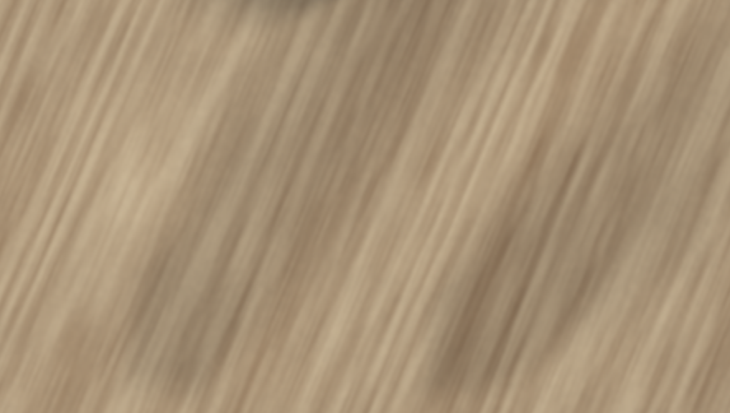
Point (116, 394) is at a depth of 11.9 centimeters.
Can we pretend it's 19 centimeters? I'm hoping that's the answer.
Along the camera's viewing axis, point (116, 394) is 11.9 centimeters out.
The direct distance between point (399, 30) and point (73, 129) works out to 3.9 centimeters.
